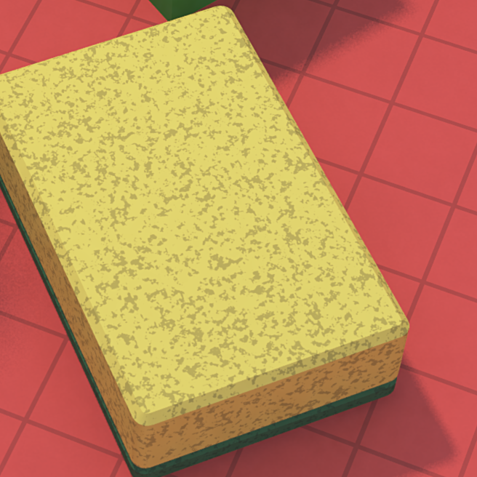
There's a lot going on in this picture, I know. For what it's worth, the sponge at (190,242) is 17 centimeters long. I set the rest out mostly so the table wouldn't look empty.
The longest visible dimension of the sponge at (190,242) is 17 centimeters.
